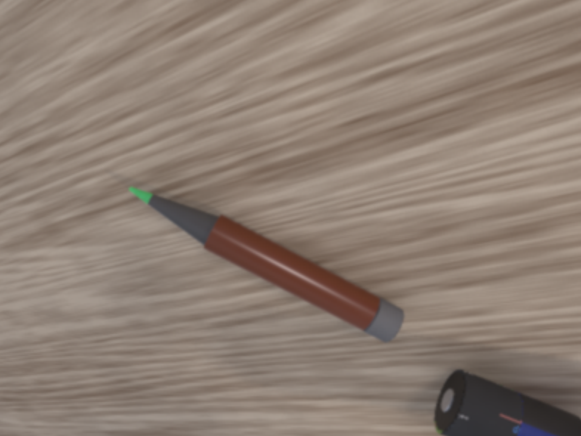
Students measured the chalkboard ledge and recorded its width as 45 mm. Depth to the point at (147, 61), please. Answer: Around 191 mm
